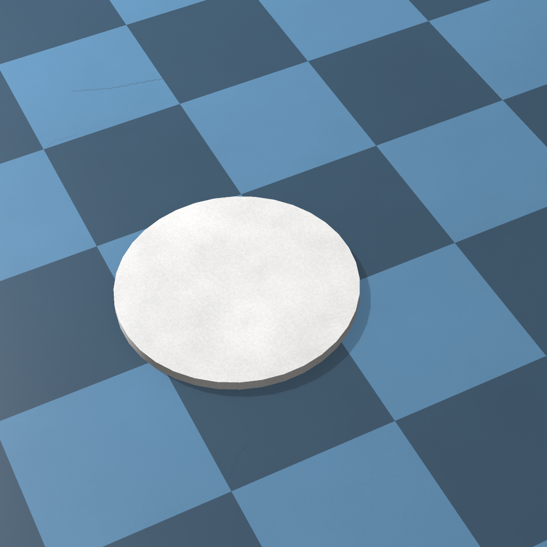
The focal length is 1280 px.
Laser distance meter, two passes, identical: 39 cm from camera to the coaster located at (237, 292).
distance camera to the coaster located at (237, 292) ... 39 cm
